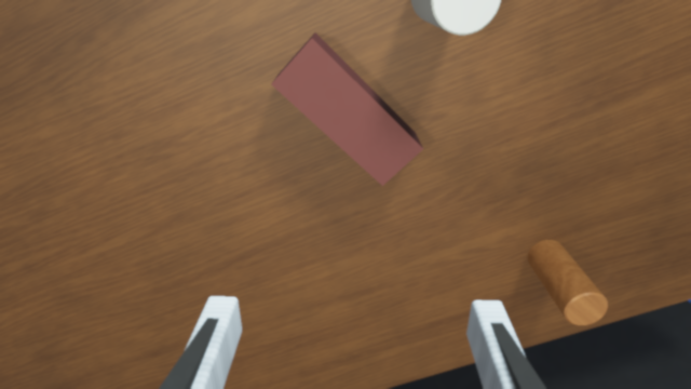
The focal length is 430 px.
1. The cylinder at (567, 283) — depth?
34 cm
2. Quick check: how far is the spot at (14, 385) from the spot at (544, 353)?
69.8 cm
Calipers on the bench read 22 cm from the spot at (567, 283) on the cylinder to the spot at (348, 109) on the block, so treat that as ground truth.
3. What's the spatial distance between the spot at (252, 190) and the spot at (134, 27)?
14.9 cm
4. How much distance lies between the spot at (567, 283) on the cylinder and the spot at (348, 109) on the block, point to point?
22 cm
